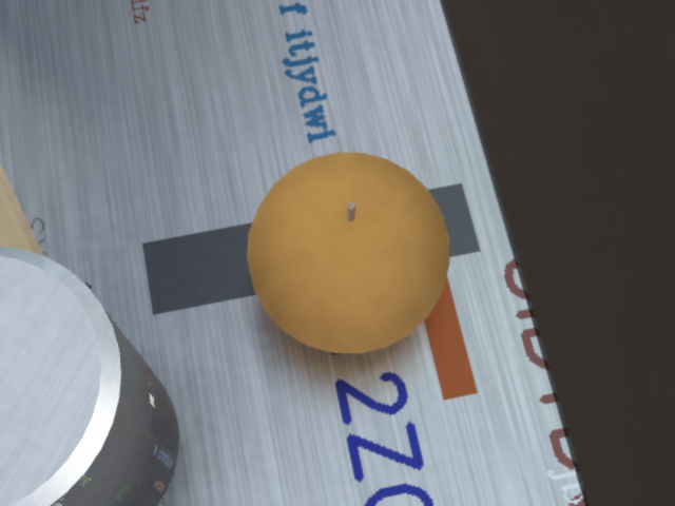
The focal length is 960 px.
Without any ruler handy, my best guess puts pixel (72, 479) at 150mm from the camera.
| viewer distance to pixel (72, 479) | 230mm |
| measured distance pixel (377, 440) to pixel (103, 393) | 131mm |
